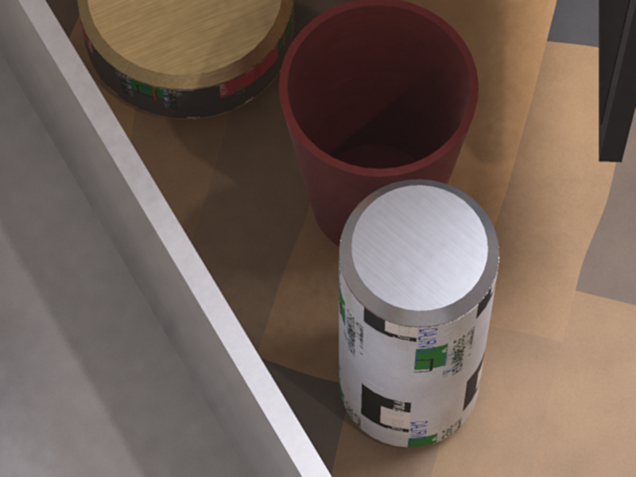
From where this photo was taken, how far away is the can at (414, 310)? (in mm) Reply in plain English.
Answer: Its depth is about 799 mm.
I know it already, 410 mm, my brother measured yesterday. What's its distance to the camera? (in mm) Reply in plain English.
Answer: It's 410 mm, as stated.
